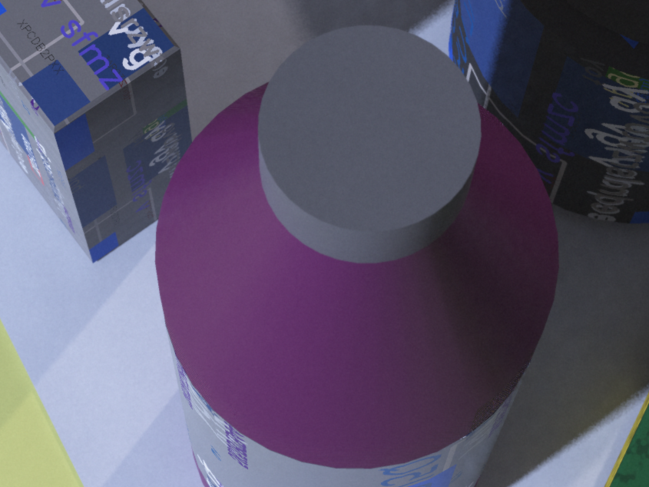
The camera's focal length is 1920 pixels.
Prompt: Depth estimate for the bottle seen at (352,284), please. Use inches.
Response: 10.7 in

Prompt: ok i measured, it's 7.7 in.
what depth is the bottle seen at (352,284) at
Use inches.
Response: 7.7 in

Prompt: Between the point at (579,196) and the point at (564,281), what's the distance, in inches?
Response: 0.6 in

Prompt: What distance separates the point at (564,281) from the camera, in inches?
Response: 11.9 in

